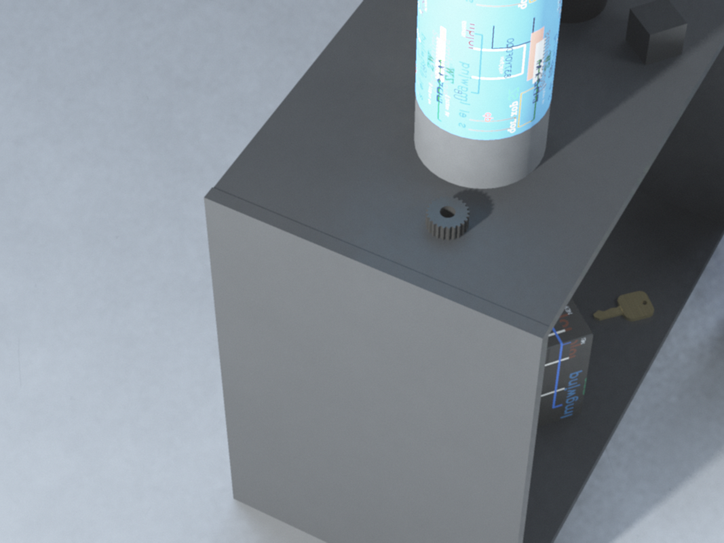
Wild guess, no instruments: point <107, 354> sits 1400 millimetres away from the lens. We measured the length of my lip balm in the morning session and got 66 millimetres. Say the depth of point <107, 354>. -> 1368 millimetres or so.
